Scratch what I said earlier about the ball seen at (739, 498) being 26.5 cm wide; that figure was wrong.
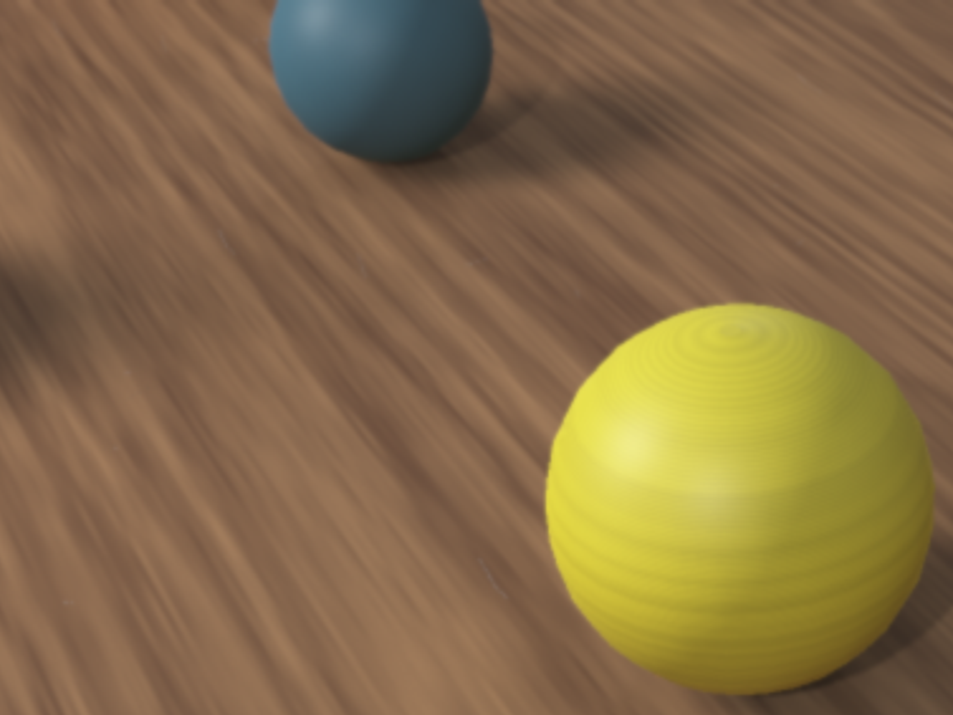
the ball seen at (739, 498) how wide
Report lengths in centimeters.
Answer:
Approx. 6.3 cm
